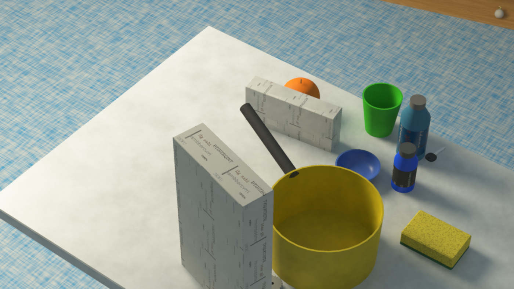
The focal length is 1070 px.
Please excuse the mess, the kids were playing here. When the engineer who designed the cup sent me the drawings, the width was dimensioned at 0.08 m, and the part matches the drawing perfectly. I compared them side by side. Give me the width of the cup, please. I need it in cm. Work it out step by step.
True span = 8.0 cm (your figure)
No estimate is needed, so the answer is 8.0 cm.
